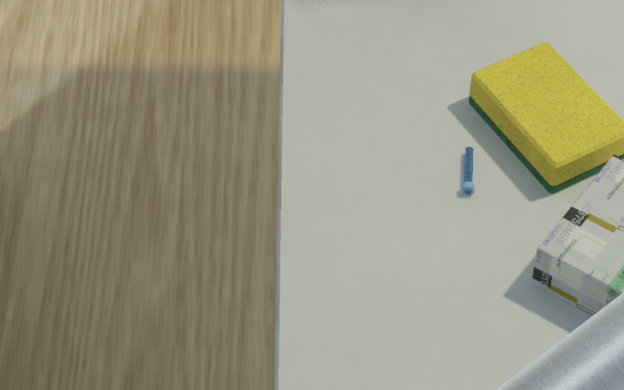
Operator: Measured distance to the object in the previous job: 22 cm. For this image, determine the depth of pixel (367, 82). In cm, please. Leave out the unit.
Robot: 114.7
